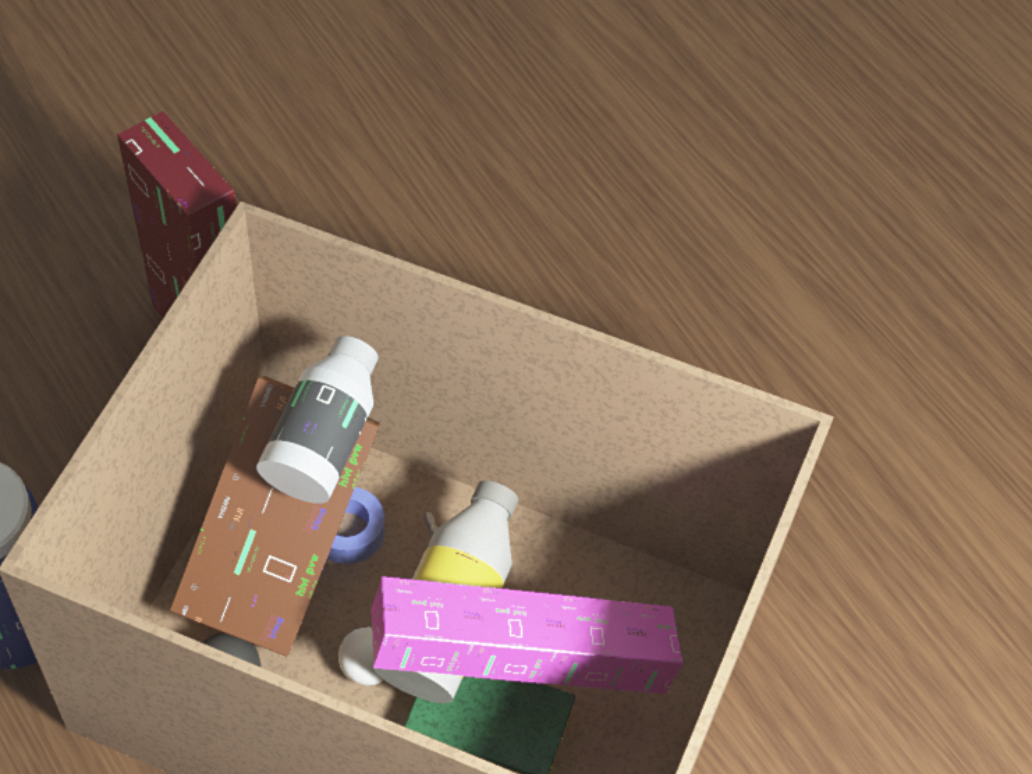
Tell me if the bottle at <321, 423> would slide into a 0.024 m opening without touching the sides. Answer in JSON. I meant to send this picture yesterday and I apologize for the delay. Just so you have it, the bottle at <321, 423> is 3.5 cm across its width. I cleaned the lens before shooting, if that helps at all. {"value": false}
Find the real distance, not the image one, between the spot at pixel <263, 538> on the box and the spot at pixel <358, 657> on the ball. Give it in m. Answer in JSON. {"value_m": 0.074}
